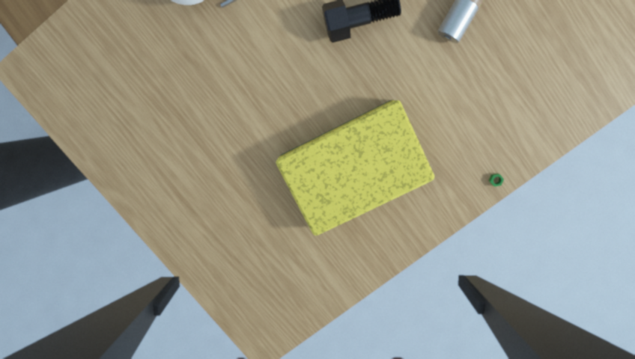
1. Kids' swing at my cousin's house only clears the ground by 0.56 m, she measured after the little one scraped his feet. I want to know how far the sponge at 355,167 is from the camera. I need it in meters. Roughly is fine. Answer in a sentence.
The z-distance from the camera to the sponge at 355,167 is 0.34 m.
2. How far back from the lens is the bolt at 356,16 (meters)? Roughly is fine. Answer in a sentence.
The camera is separated from the bolt at 356,16 by 0.32 m.
